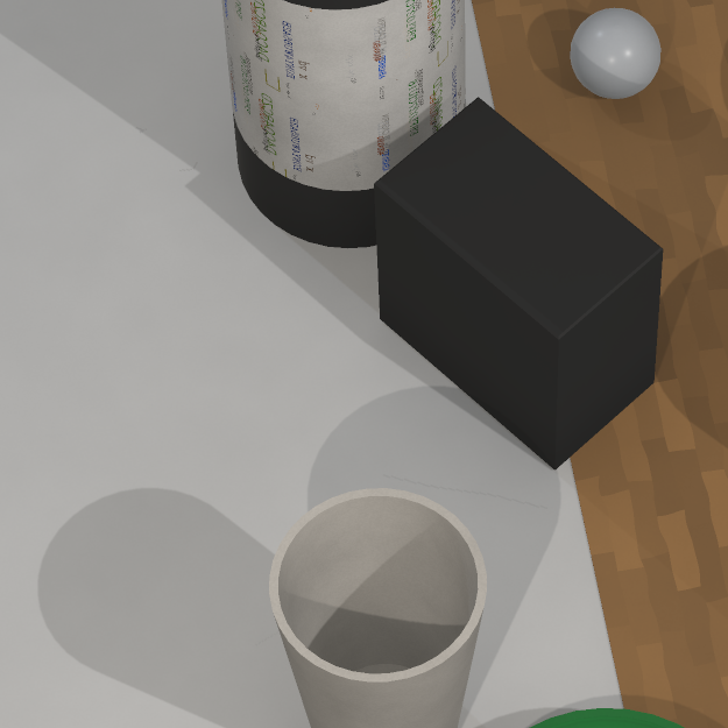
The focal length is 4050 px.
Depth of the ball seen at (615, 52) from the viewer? Maybe 1.54 meters.
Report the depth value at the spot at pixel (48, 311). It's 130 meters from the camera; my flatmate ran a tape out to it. Roughly 1.53 meters. The 130 meters figure must have the wrong number or unit.
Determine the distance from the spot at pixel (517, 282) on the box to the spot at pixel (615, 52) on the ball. Around 0.16 meters.
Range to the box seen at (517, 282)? Somewhere near 1.41 meters.
